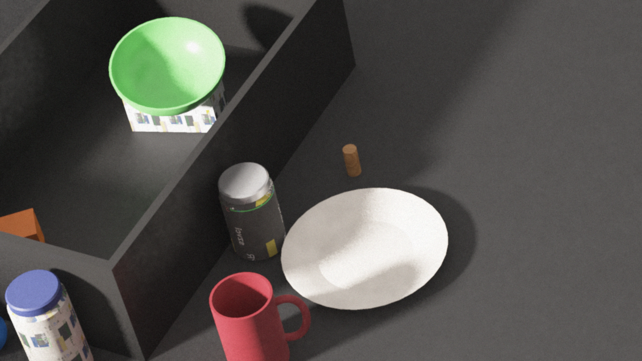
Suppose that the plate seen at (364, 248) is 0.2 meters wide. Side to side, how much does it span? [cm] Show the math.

True size ≈ 20.0 cm, as given
So the width is 20.0 cm.
